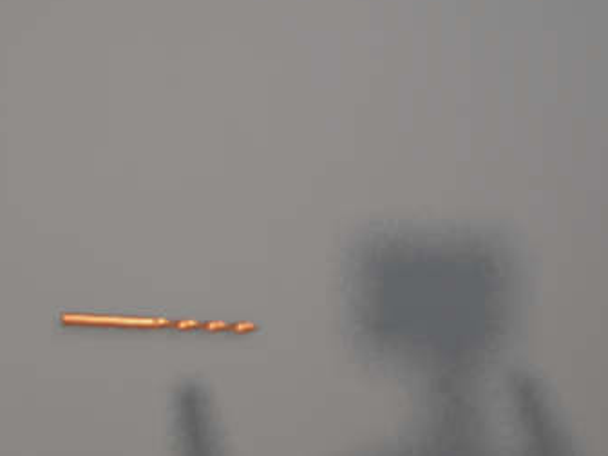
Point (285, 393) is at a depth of 9.2 inches.
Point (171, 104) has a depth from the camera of 8.8 inches.
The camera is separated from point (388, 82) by 9.7 inches.
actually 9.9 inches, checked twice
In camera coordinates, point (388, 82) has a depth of 9.9 inches.
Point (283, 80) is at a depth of 9.4 inches.
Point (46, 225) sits 8.5 inches from the camera.
